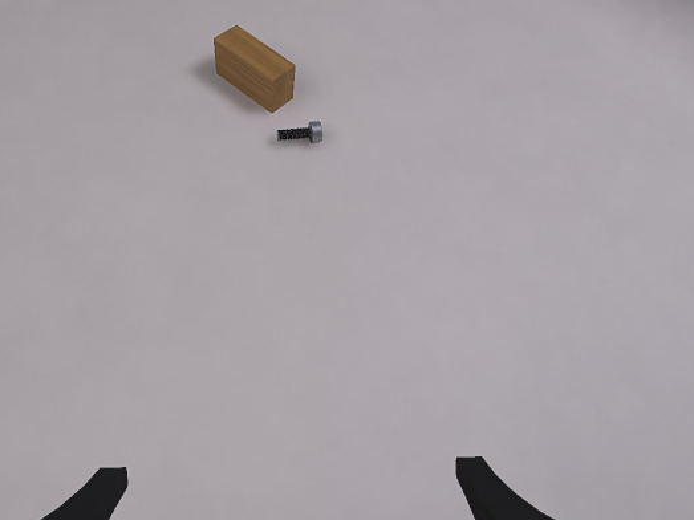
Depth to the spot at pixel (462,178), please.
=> 401 millimeters
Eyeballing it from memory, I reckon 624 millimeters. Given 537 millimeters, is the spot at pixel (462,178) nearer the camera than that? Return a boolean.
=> true
